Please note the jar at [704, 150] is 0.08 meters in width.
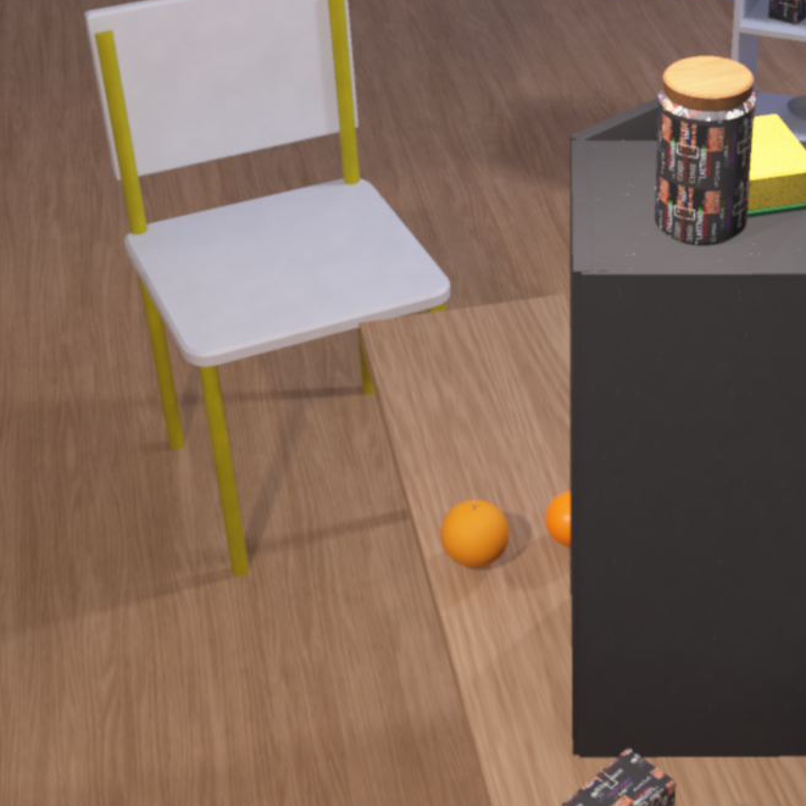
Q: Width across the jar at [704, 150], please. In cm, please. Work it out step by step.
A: Actual span = 8.0 cm (from the question)
No estimate is needed, so the answer is 8.0 cm.
